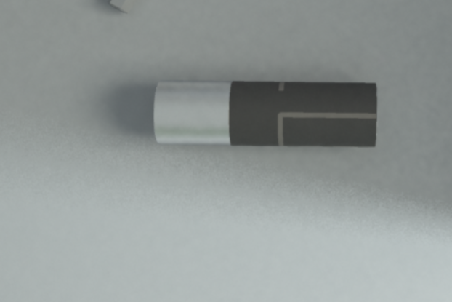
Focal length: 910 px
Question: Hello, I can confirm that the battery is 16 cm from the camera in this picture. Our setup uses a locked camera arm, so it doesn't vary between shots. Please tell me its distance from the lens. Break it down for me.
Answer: Distance from the camera = 16.0 cm (given)
No estimate is needed, so the answer is 16.0 cm.
